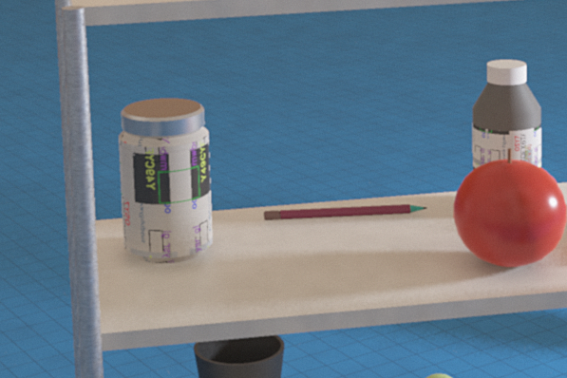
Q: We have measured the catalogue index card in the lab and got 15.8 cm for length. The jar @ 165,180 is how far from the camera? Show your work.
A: Physical size ≈ 11.7 cm
Opposite edges: (162, 99), (168, 262)
Size in the image = √((168 - 162)² + (262 - 99)²) = 163 px
Focal length ≈ 1490 px
Depth = focal length · physical size / size in the image = 1490 · 11.7 / 163 = 107.0 cm
